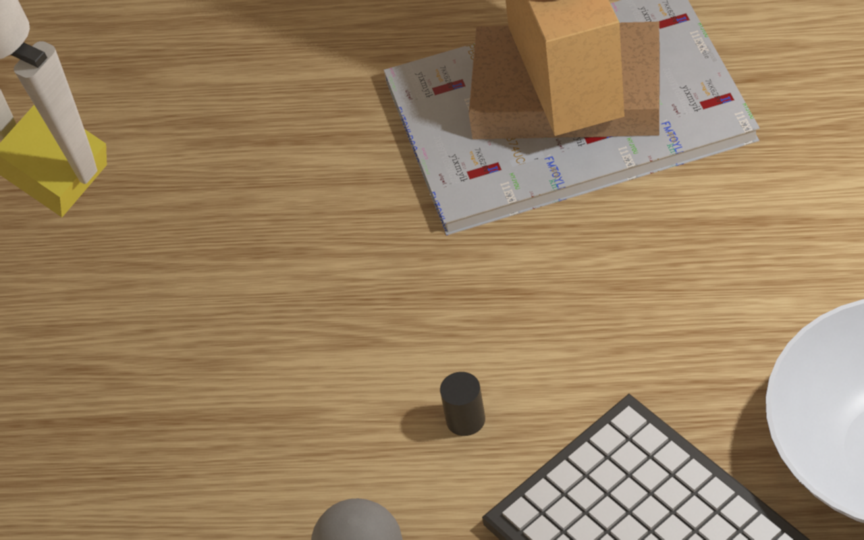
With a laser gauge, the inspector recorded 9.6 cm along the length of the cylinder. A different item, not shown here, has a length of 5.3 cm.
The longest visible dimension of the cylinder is 9.6 cm.
